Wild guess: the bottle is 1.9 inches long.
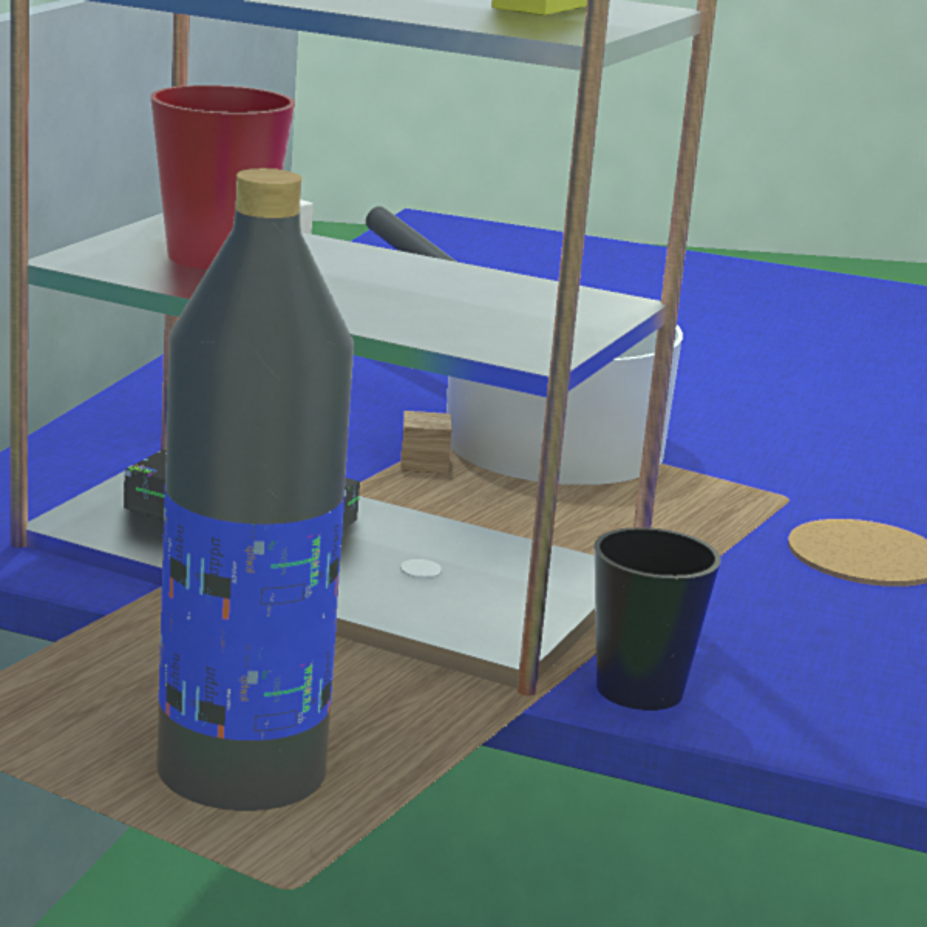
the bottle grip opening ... 3.4 inches
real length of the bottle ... 12.4 inches
